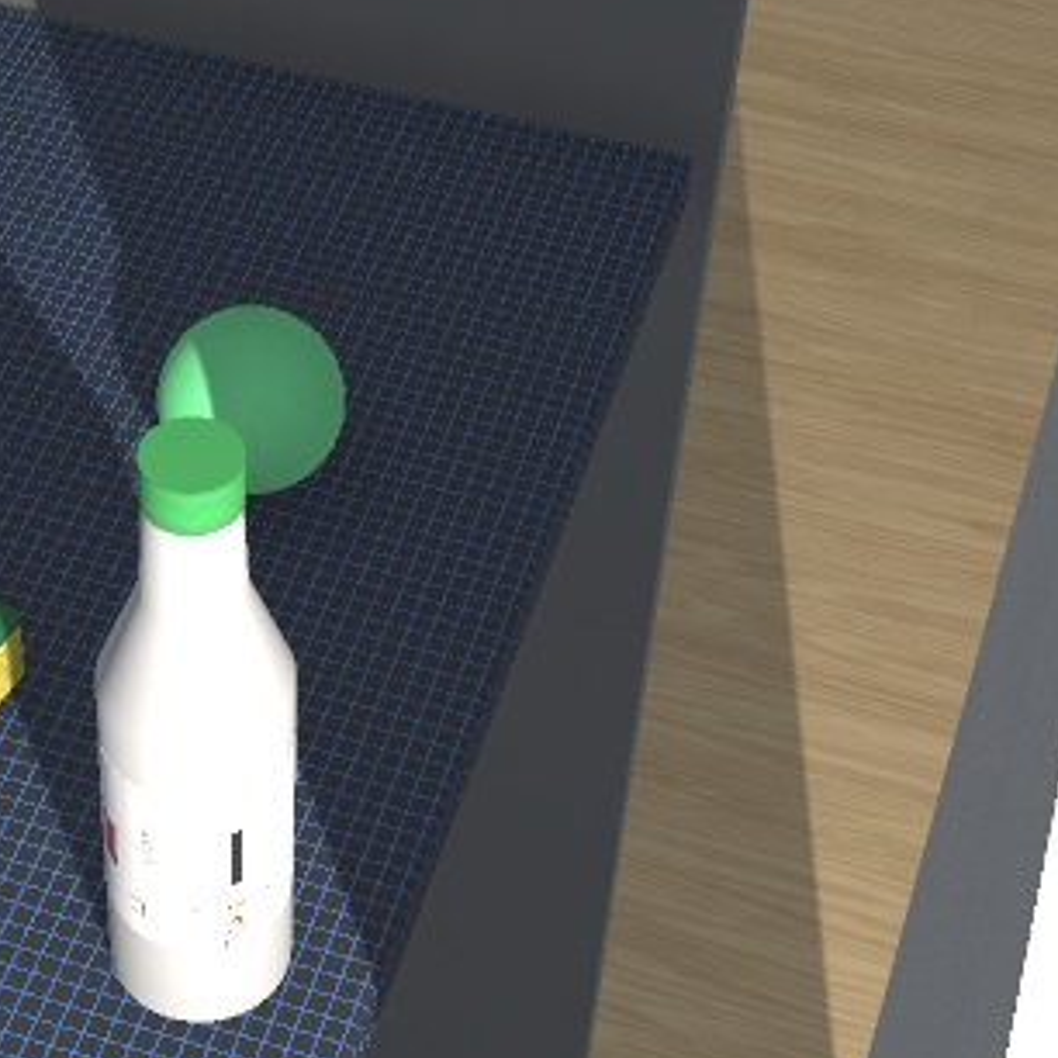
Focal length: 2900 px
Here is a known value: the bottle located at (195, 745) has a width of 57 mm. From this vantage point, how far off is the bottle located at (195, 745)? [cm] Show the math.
Actual size ≈ 5.7 cm (from the question)
Endpoints: (98, 720), (292, 720)
Size in pixels = 292 − 98 = 194 px
Distance from the camera = focal length × actual size / size in pixels = 2900 × 5.7 / 194 = 85.2 cm
